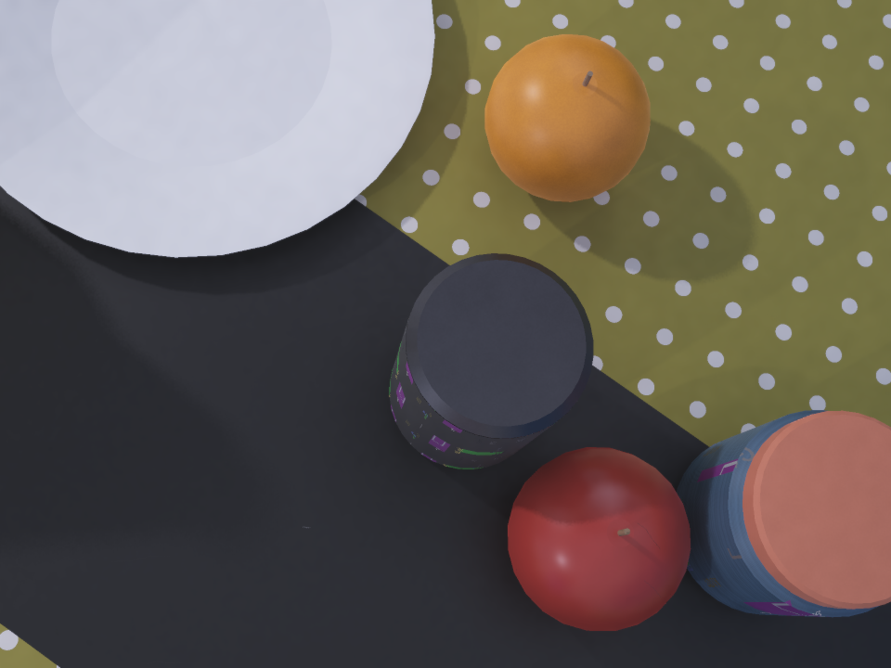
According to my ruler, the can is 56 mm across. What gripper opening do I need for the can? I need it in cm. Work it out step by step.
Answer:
True span ≈ 5.6 cm (from the question)
Answer: 5.6 cm
